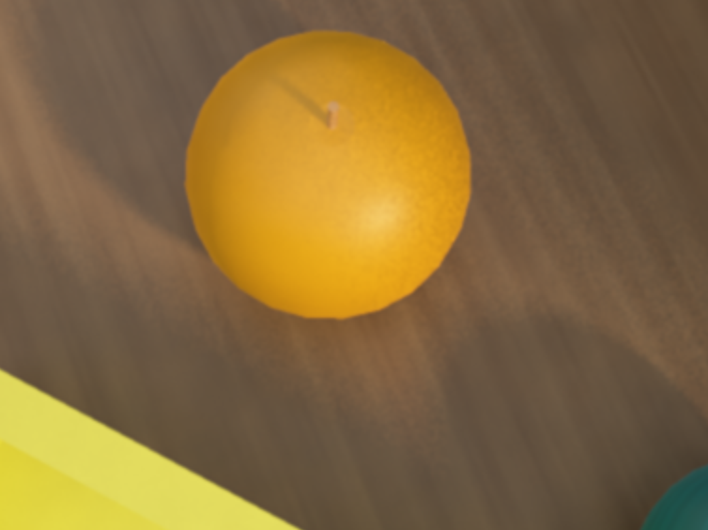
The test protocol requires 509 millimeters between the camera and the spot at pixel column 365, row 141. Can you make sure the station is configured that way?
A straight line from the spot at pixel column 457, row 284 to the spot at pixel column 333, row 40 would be 88 millimeters long.
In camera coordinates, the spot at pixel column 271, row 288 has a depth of 262 millimeters.
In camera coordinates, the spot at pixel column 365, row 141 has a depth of 248 millimeters.
